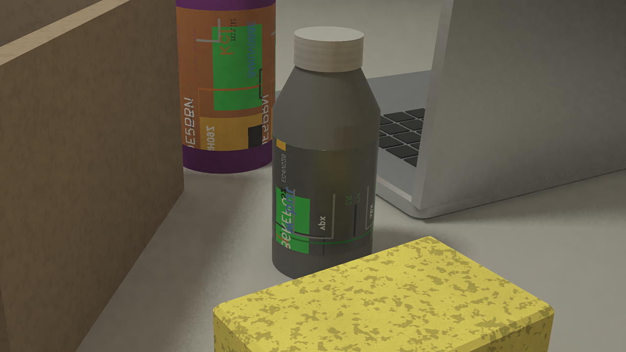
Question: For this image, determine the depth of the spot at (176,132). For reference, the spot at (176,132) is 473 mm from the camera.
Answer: 473 mm

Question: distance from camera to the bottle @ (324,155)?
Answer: 365 mm

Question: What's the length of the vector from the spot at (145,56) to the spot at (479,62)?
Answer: 185 mm

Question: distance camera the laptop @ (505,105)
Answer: 454 mm

